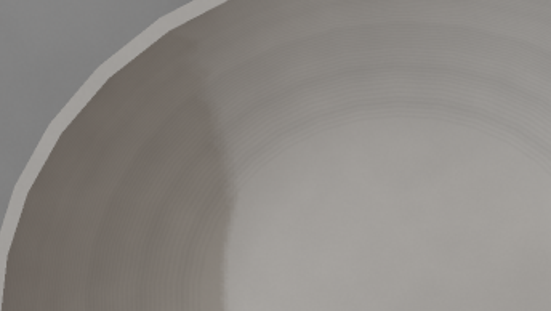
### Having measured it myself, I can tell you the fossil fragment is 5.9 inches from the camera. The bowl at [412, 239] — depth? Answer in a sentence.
Measured from the camera, the bowl at [412, 239] is 8.4 inches away.

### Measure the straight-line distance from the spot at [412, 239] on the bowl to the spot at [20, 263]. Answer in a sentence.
A straight line from the spot at [412, 239] on the bowl to the spot at [20, 263] would be 3.7 inches long.

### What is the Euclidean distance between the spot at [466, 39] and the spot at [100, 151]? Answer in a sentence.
The straight-line distance between the spot at [466, 39] and the spot at [100, 151] is 3.3 inches.

